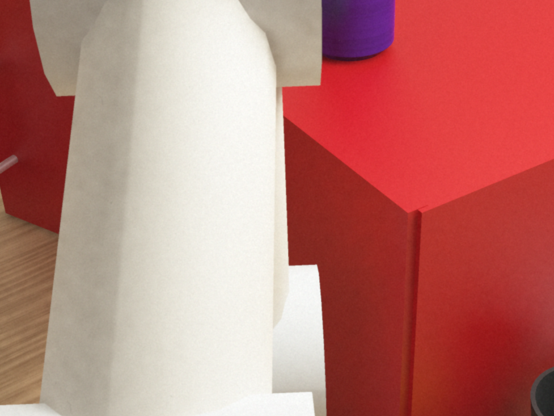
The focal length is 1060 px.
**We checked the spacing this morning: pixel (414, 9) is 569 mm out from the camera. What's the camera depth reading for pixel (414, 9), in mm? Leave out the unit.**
569

